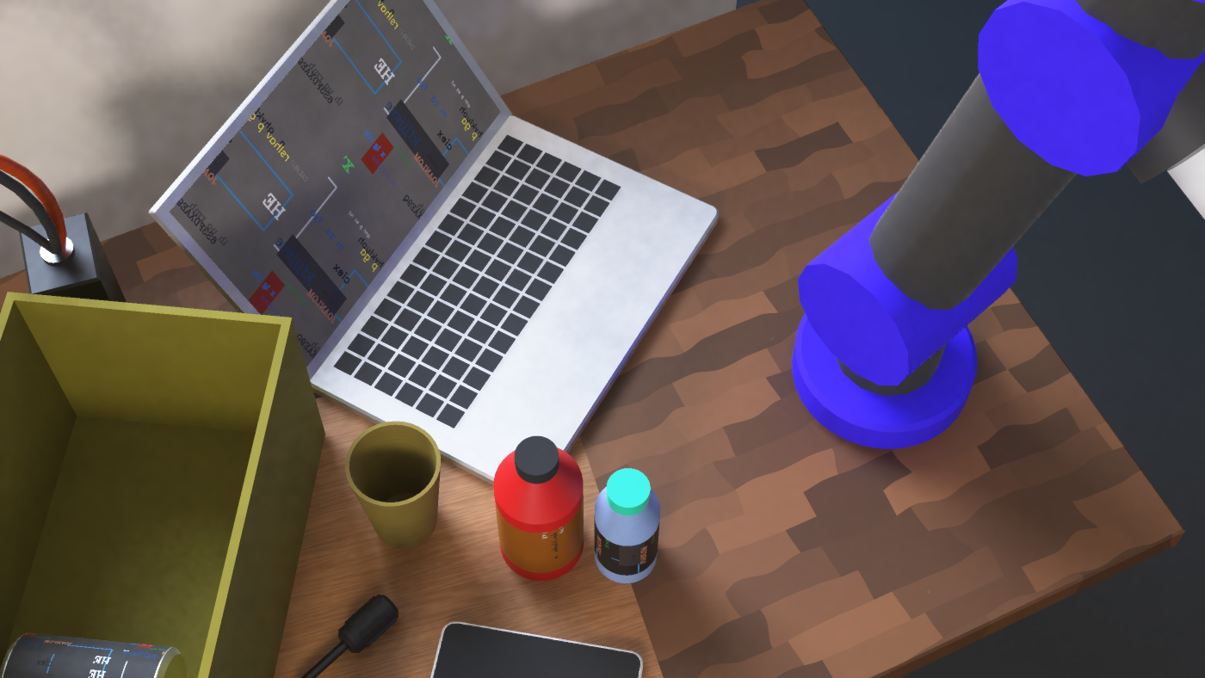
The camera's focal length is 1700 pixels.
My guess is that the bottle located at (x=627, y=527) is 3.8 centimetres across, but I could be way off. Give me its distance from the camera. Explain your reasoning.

Real span ≈ 4.4 cm
Opposite edges: (595, 525), (658, 525)
Span in pixels = 658 − 595 = 63 px
Distance from the camera = focal length × real span / span in pixels = 1700 × 4.4 / 63 = 118.7 cm
